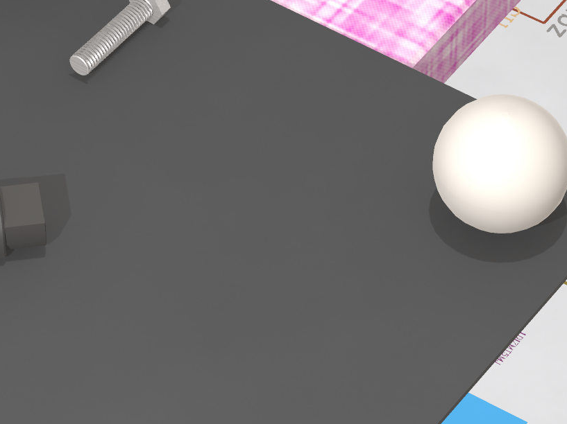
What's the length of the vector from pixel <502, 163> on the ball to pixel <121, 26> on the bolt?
about 15 cm

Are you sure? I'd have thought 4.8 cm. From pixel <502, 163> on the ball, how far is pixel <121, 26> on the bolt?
about 15 cm

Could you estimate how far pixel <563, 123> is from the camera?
about 211.2 cm

